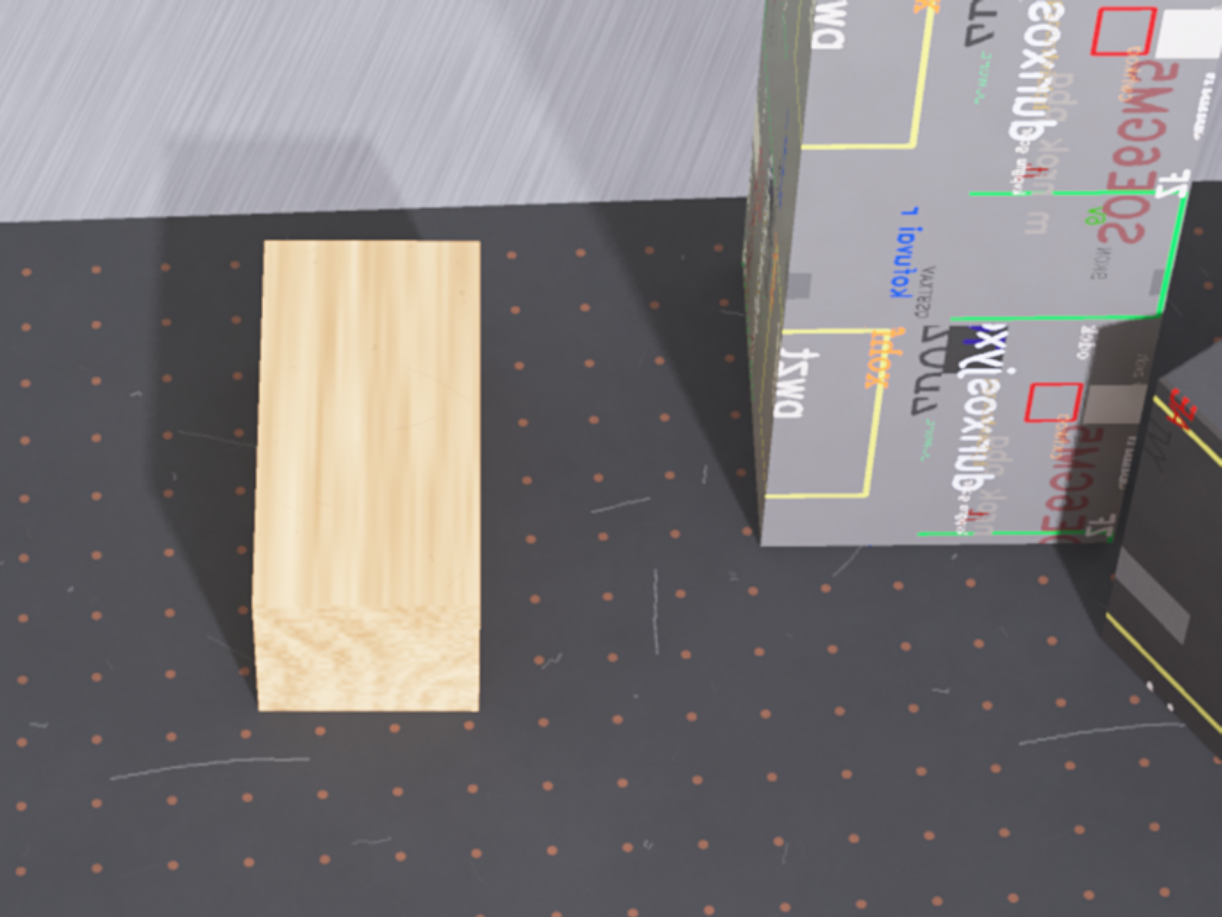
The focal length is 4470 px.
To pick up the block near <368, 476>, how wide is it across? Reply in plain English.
Something like 42 mm.

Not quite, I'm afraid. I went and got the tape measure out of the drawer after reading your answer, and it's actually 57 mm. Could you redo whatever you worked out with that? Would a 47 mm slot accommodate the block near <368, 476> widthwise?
No.

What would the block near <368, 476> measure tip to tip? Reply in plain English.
128 mm end to end.

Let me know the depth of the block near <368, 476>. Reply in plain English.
1156 mm.

